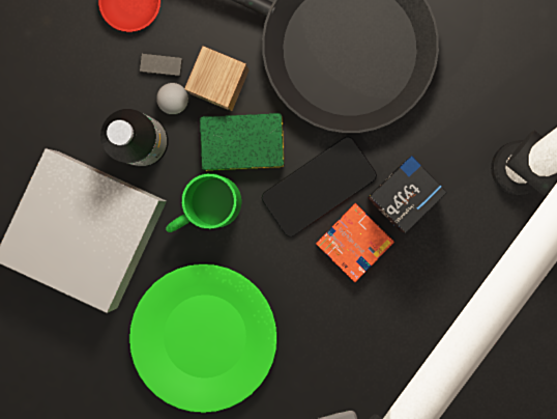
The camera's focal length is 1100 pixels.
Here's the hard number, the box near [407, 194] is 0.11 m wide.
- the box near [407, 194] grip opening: 0.11 m
